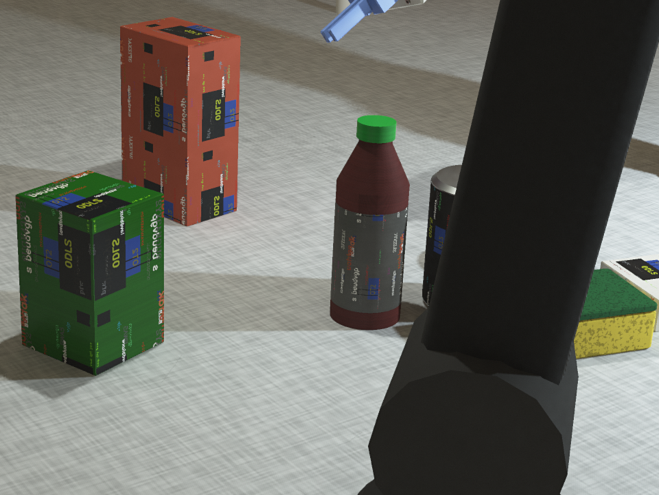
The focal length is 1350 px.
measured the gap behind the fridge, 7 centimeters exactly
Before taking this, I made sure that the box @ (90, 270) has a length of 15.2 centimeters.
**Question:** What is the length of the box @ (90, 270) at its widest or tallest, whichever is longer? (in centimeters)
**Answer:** 15.2 centimeters

